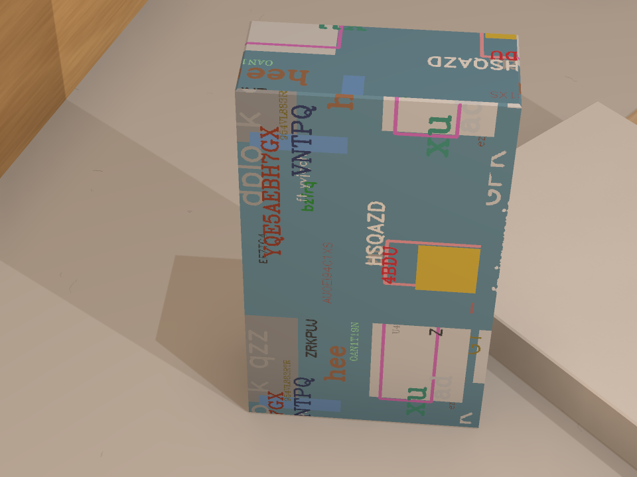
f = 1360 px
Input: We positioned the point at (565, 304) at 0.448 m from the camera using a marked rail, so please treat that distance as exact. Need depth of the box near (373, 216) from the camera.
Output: about 0.375 m
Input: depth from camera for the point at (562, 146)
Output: about 0.51 m
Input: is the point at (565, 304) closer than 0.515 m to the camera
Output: yes
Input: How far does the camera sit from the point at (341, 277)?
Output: about 0.392 m
